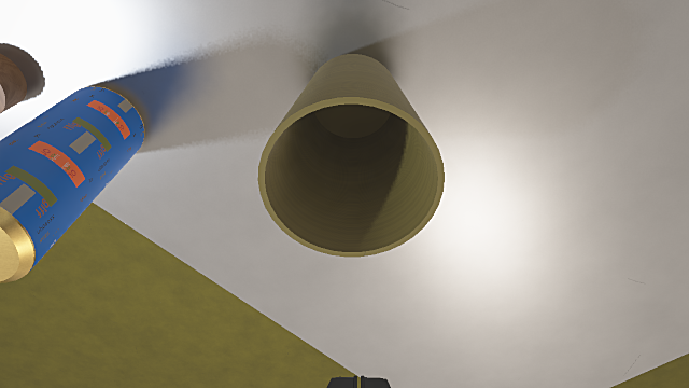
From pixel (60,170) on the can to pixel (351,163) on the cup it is 6.2 inches.
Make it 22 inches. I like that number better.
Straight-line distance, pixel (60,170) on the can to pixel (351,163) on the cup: 6.2 inches.
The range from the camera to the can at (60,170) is 8.8 inches.
